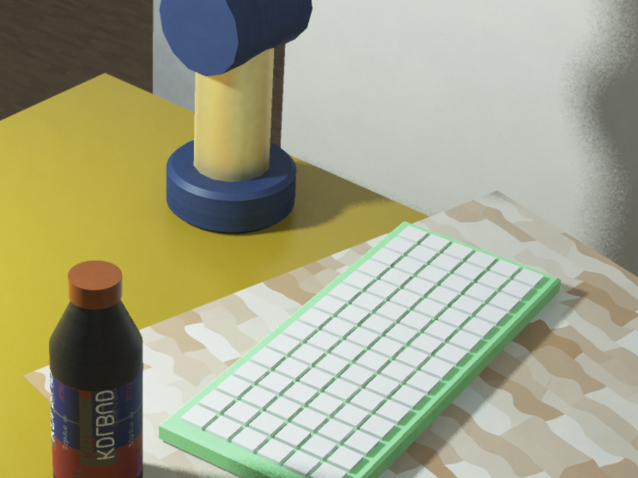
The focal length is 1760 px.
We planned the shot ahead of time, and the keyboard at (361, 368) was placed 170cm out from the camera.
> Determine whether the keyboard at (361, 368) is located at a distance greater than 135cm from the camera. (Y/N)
Y
